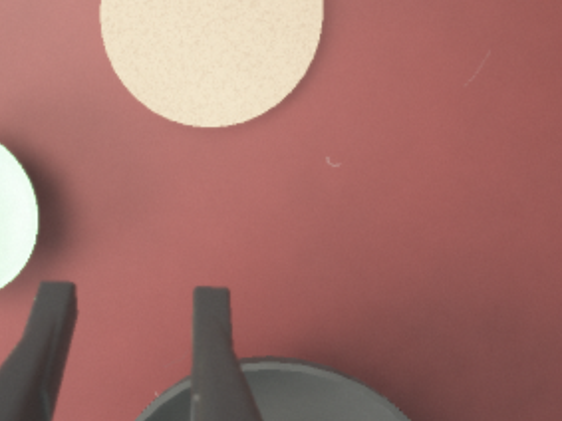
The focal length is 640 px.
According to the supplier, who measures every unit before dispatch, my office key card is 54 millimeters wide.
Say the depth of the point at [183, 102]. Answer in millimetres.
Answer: About 283 millimeters.
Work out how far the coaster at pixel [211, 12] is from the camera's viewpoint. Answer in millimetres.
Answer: Maybe 275 millimeters.
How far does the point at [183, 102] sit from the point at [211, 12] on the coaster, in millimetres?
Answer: About 41 millimeters apart.
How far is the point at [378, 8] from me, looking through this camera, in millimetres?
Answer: Estimated at 282 millimeters.
